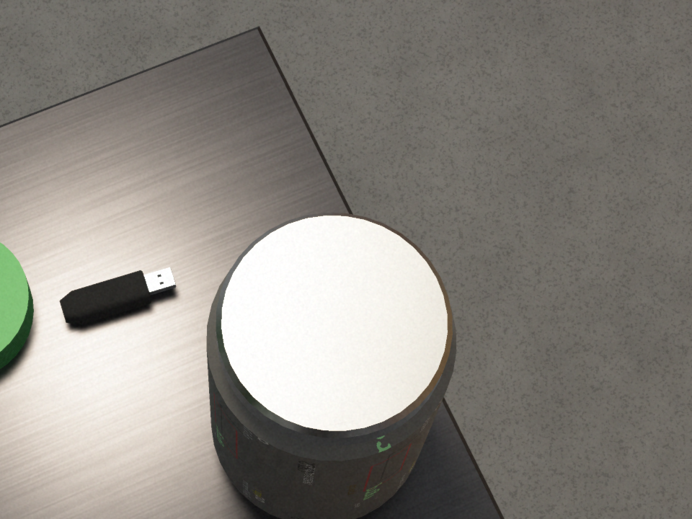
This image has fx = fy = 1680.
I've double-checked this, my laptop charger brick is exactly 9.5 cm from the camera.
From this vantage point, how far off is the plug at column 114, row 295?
71 cm
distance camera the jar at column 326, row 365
57.3 cm
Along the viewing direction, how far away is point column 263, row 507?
68.5 cm
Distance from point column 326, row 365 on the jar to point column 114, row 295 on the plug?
16.6 cm
